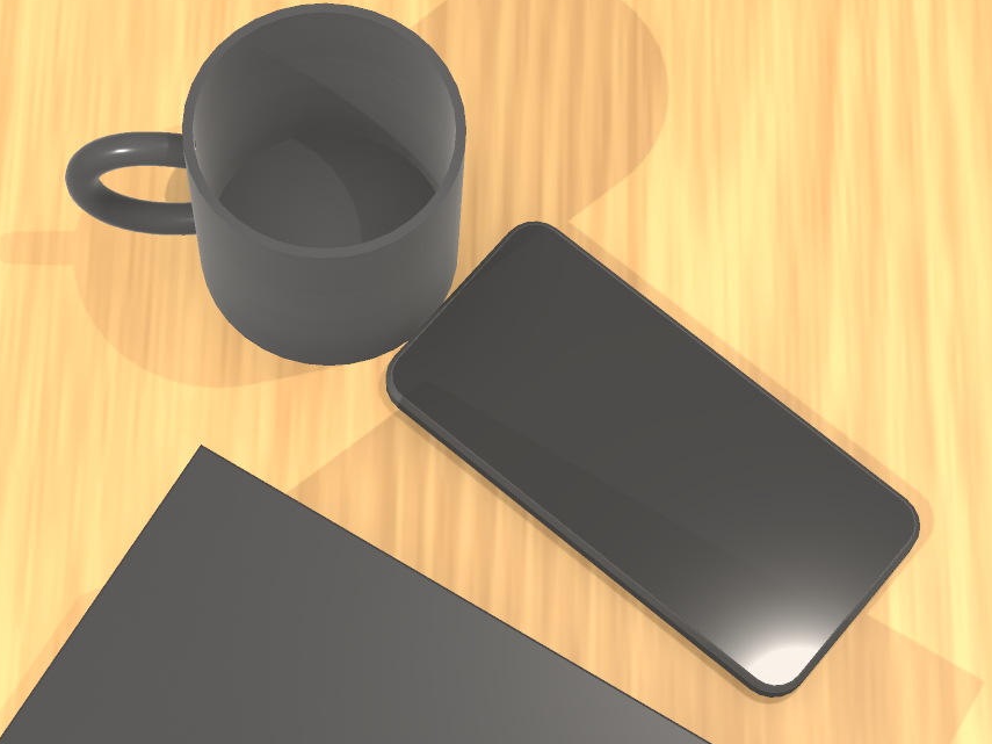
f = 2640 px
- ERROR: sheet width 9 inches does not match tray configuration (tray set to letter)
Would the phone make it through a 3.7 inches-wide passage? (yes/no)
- Yes.
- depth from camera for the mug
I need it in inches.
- Approximately 32.7 inches.
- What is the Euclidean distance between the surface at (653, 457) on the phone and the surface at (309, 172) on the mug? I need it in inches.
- Approximately 5.6 inches.
